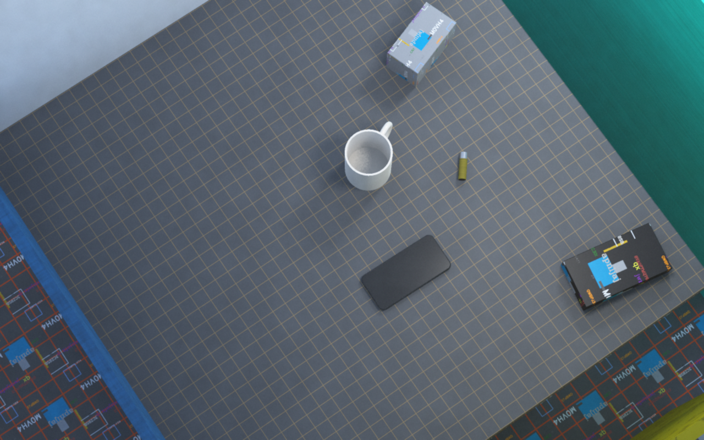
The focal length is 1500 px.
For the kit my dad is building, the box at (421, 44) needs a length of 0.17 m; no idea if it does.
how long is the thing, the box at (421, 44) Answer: 0.14 m.
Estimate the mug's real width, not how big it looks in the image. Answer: 0.08 m.
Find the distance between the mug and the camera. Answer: 2.67 m.
